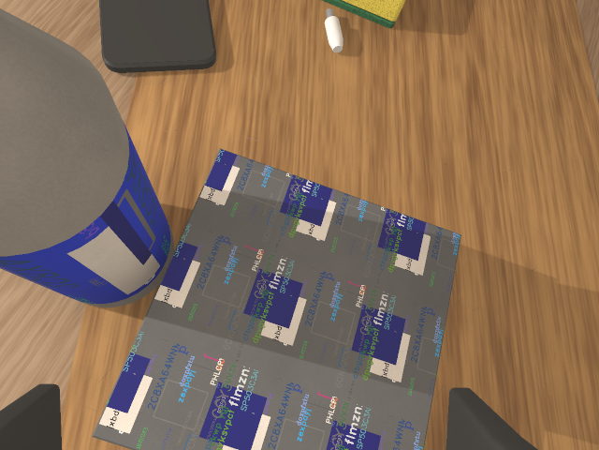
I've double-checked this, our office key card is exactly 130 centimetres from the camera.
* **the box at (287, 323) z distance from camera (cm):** 20
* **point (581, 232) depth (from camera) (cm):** 29
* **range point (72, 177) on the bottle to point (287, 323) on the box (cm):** 12
